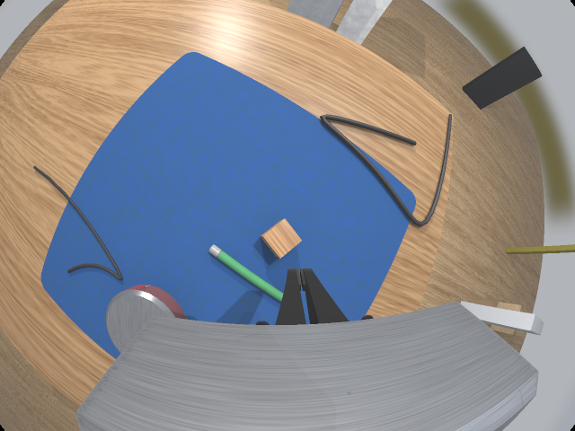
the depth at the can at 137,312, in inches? 6 in
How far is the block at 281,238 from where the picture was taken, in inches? 8 in
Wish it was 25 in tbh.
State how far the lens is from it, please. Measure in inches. 8 in
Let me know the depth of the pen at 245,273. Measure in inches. 8 in
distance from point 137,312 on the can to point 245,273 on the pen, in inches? 4 in
